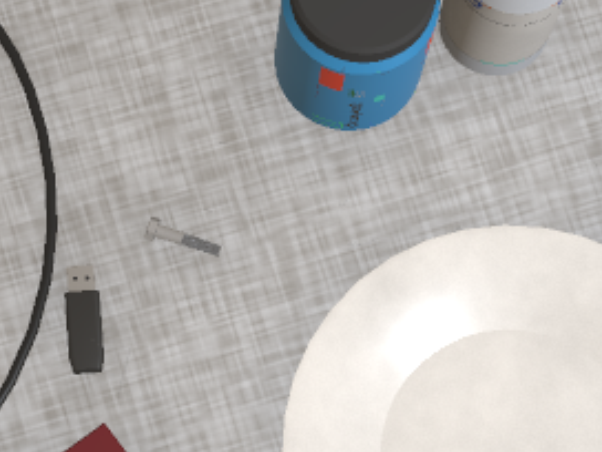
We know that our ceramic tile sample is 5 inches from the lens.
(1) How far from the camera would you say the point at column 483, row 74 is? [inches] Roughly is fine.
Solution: 45
